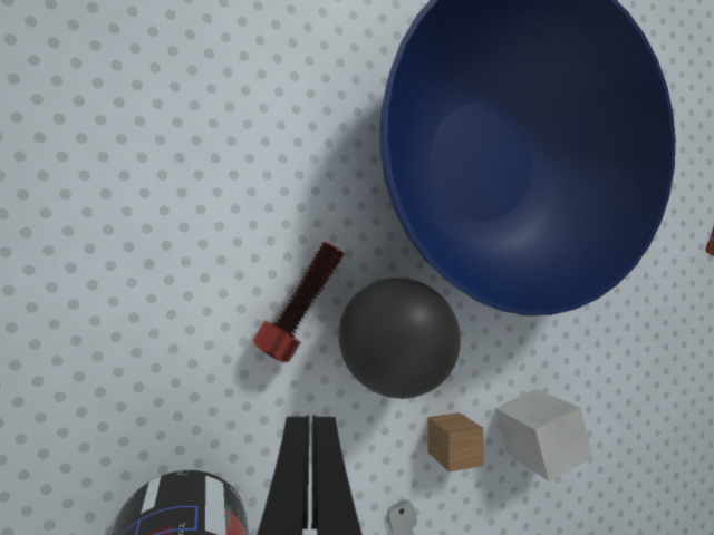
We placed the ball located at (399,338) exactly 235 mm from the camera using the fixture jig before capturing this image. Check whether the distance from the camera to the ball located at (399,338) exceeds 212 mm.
yes
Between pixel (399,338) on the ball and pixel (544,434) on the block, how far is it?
It comes to 164 mm.
